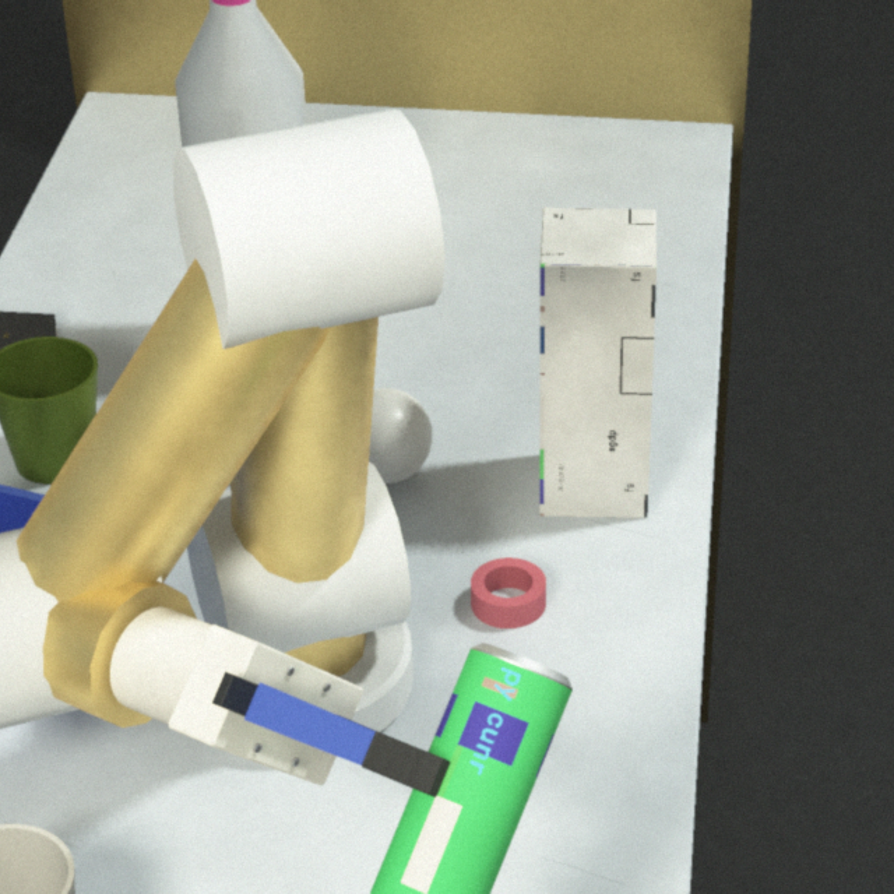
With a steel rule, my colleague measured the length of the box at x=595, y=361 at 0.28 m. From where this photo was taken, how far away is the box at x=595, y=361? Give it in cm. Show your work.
True size ~ 28.0 cm (given)
Opposite edges: (594, 515), (599, 208)
Size in pixels = sqrt((599 - 594)**2 + (515 - 208)**2) = 307 px
Focal length ~ 2310 px
Depth = focal length * true size / size in pixels = 2310 * 28.0 / 307 = 210.7 cm
